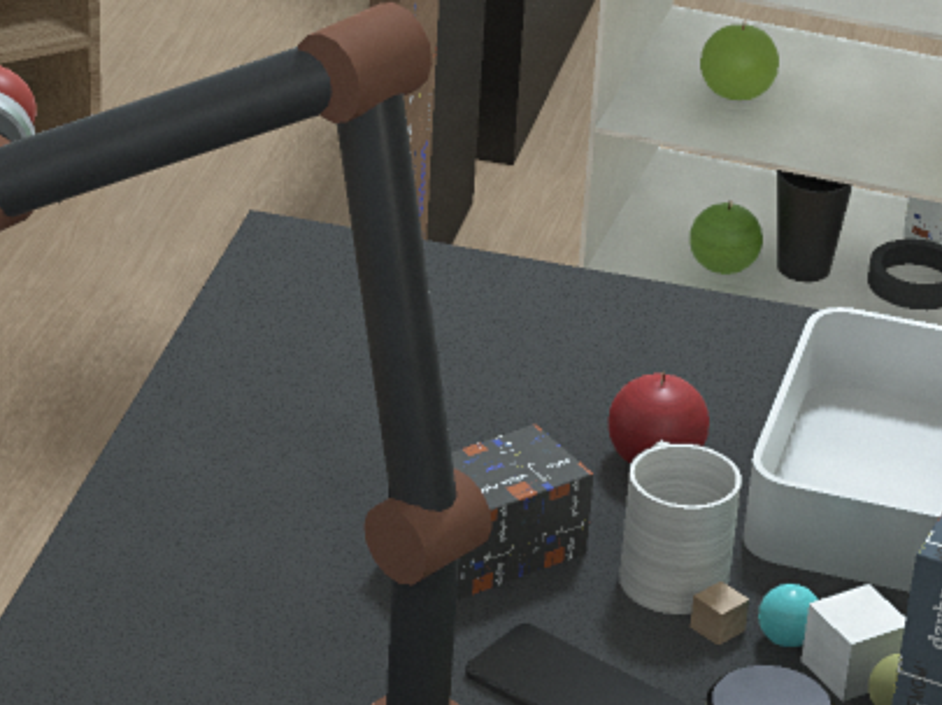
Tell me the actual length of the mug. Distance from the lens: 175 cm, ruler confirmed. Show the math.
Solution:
Depth ≈ 175.0 cm (from the question)
Endpoints: (668, 613), (689, 444)
Size in pixels = sqrt((689 - 668)^2 + (613 - 444)^2) = 170 px
Focal length ≈ 3330 px
Real size = depth * size in pixels / focal length = 175.0 * 170 / 3330 = 8.9 cm
